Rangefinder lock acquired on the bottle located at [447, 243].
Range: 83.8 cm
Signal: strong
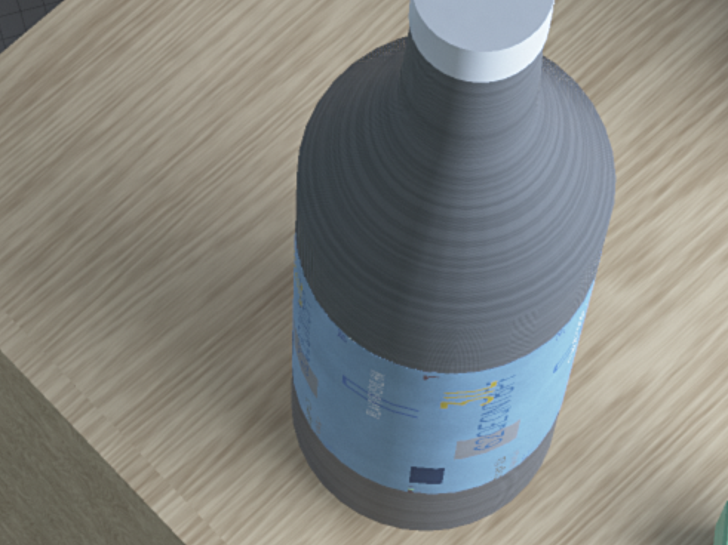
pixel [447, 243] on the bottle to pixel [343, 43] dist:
25.4 cm
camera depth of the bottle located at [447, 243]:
83.8 cm
